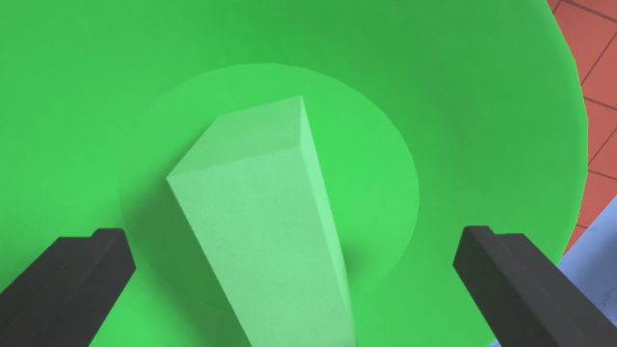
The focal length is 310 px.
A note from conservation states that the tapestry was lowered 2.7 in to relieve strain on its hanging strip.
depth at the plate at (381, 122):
4.1 in.
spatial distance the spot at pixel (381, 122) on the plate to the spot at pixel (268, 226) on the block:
2.2 in.
